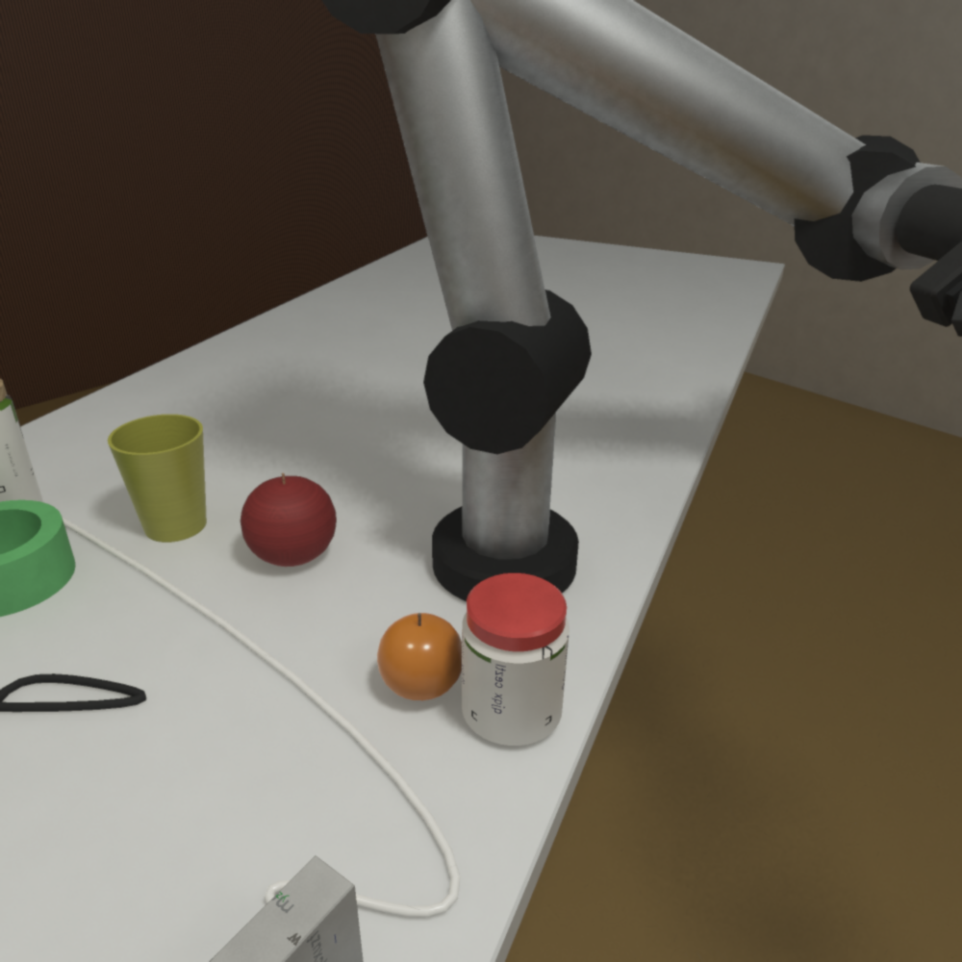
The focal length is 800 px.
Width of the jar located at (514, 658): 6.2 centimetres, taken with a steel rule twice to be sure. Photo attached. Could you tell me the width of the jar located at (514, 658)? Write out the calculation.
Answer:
Real span = 6.2 cm (given)
So the width is 6.2 cm.
